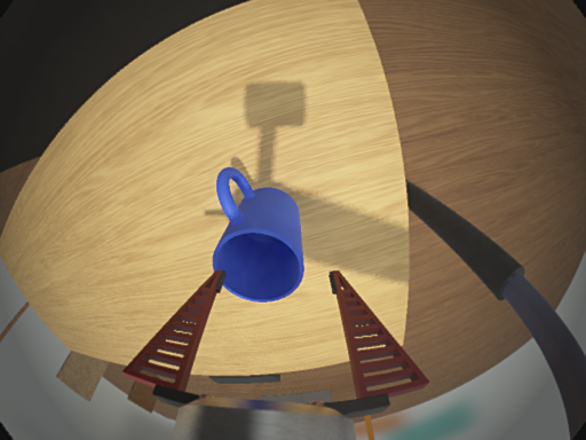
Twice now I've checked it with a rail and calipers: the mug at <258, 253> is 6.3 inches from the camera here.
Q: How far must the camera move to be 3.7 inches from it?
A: It works out to 2.6 inches.
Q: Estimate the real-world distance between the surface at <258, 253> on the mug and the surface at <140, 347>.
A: 12.8 inches
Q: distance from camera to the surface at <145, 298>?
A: The camera is 8.3 inches from the surface at <145, 298>.
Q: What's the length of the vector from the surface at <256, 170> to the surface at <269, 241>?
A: It comes to 2.2 inches.
